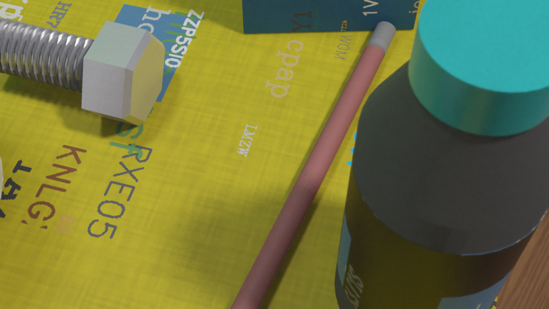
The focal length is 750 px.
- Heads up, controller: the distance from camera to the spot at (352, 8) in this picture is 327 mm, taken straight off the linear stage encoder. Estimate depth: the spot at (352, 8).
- 327 mm.
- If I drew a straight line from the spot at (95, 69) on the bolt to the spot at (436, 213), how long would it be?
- About 156 mm.
